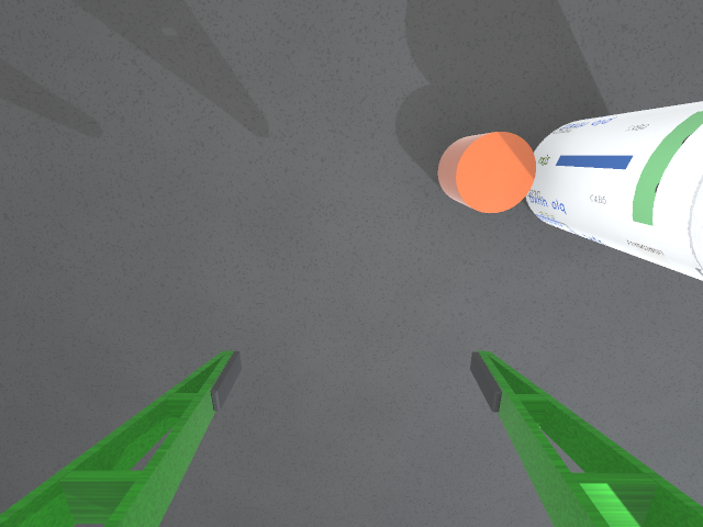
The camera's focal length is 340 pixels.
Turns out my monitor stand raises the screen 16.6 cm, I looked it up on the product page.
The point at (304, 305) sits 24.9 cm from the camera.
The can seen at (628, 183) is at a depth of 13.2 cm.
